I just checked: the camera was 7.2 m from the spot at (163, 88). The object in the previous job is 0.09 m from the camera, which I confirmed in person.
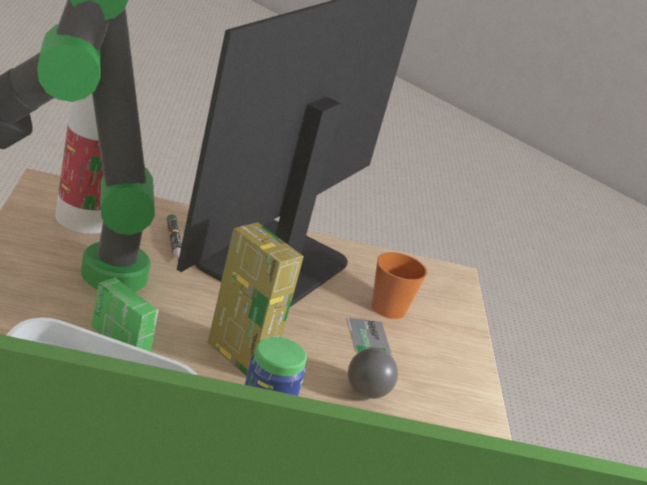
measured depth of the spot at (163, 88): 7.2 m
